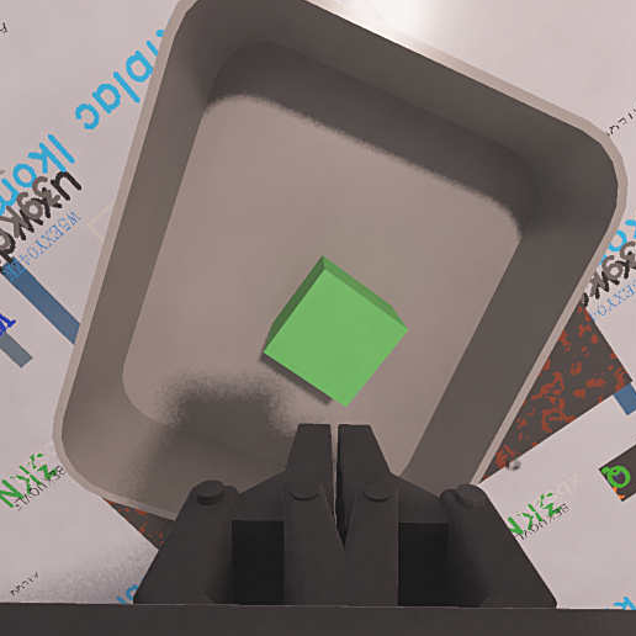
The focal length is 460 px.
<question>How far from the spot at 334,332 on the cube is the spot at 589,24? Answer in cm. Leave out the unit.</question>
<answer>25</answer>
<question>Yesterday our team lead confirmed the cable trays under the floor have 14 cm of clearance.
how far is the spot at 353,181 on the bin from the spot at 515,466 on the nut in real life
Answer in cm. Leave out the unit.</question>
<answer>25</answer>
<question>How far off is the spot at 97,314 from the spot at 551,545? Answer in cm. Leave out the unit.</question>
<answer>39</answer>
